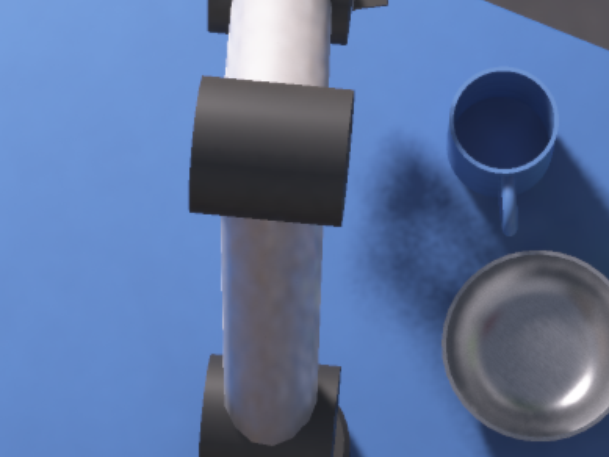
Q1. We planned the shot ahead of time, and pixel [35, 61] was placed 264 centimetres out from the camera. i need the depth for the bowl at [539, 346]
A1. 258 centimetres from the camera.

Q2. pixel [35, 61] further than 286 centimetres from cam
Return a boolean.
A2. False

